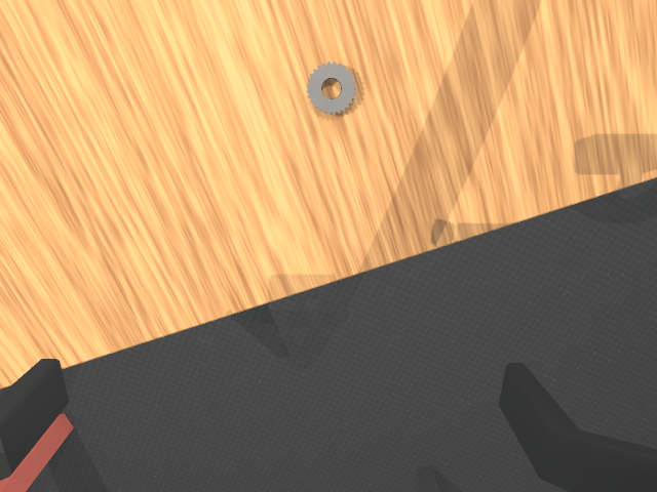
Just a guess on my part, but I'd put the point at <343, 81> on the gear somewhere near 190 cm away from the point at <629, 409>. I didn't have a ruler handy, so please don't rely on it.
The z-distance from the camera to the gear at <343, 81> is 35.1 cm.
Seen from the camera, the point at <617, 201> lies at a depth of 119.5 cm.
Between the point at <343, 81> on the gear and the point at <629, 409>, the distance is 159.2 cm.
